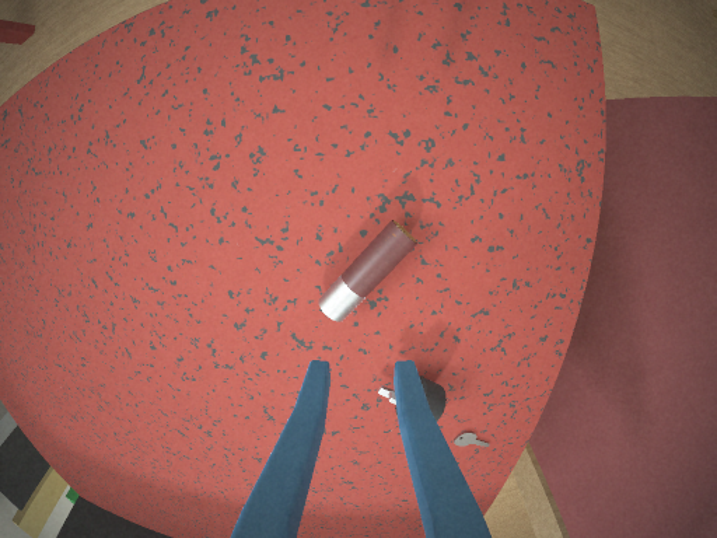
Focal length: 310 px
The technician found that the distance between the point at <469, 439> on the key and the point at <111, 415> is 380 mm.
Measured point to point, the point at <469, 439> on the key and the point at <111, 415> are 380 mm apart.
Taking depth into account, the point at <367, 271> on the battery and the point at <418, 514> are 350 mm apart.
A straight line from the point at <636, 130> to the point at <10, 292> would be 887 mm long.
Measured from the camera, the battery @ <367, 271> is 158 mm away.
